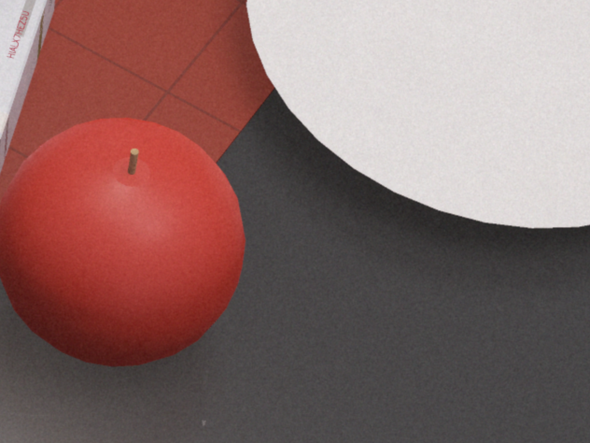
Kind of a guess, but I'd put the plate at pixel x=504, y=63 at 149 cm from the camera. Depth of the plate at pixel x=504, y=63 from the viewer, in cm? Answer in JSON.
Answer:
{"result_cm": 79.2}
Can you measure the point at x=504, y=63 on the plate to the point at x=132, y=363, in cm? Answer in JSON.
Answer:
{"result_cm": 21.6}
